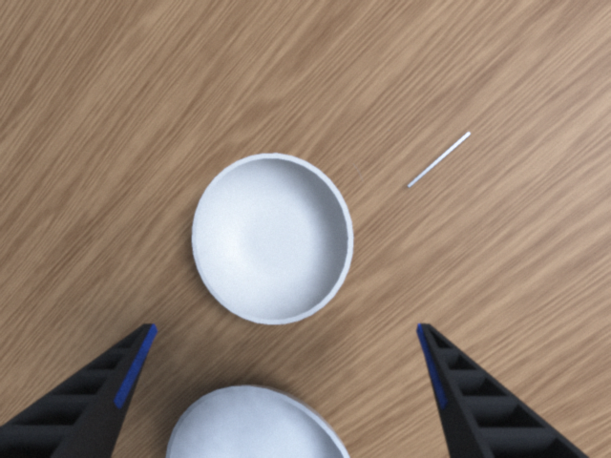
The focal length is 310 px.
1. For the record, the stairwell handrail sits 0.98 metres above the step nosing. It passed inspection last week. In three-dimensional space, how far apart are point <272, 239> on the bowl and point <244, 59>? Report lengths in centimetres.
approx. 13.2 cm
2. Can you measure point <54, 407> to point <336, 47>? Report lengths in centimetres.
approx. 23.1 cm
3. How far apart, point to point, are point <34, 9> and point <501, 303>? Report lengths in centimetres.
approx. 43.8 cm
